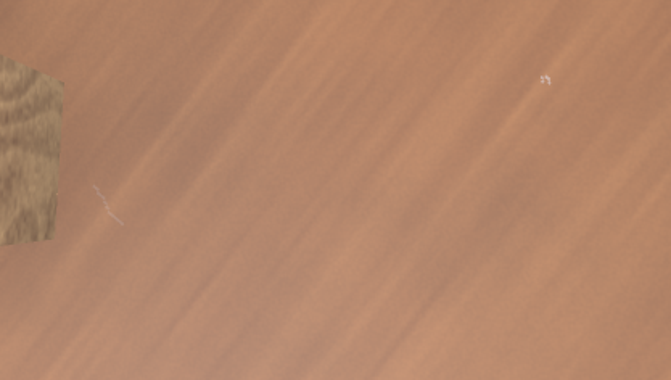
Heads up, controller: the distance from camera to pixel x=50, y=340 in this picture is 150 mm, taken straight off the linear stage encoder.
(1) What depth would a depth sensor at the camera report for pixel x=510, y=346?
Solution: 150 mm
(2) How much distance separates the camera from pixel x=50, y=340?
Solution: 150 mm
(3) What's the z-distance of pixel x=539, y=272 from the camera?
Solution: 151 mm
